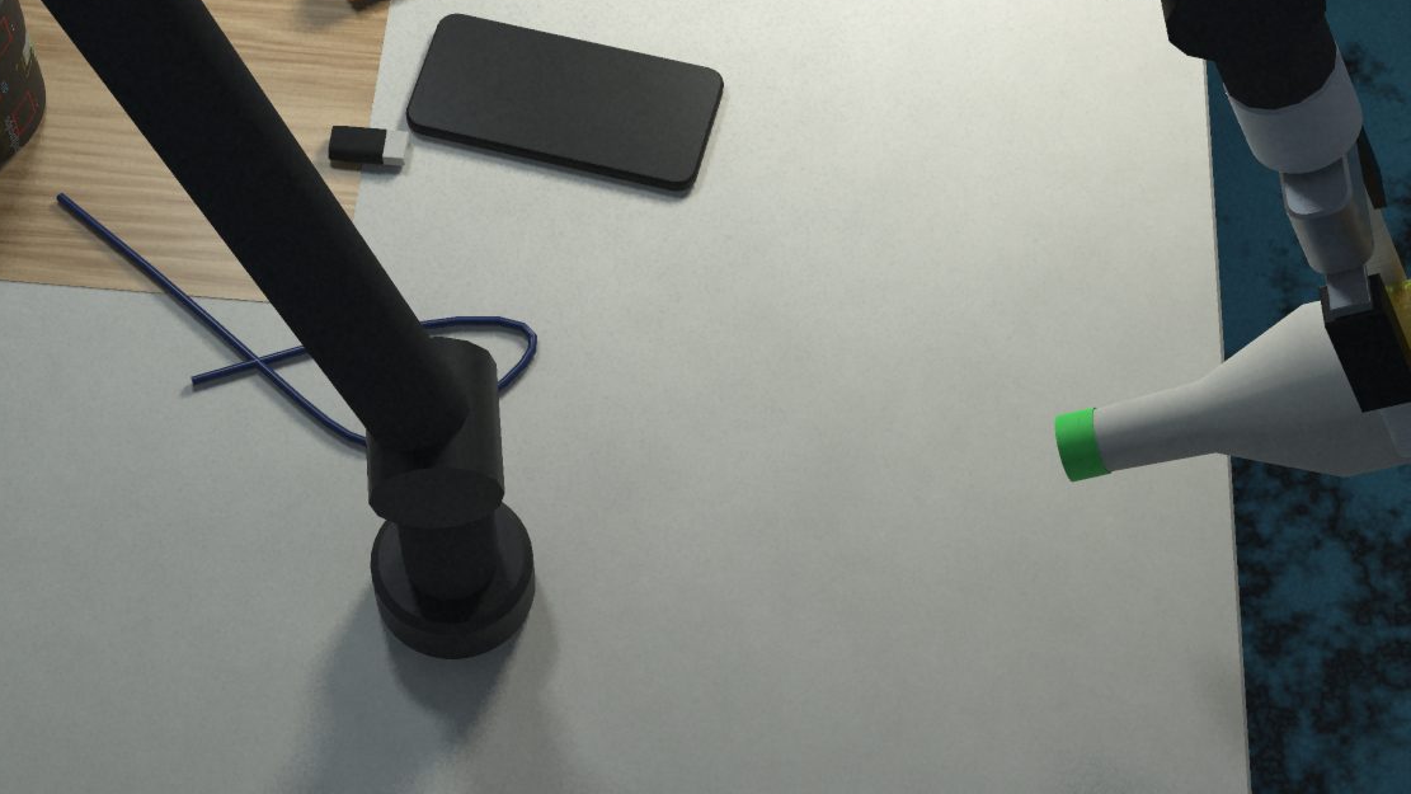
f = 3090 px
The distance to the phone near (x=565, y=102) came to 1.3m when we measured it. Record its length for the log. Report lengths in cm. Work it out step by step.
Depth = 130.0 cm (from the question)
Endpoints: (421, 69), (709, 133)
Span in the image = sqrt((709 - 421)^2 + (133 - 69)^2) = 295 px
True span = depth * span in the image / focal length = 130.0 * 295 / 3090 = 12.4 cm
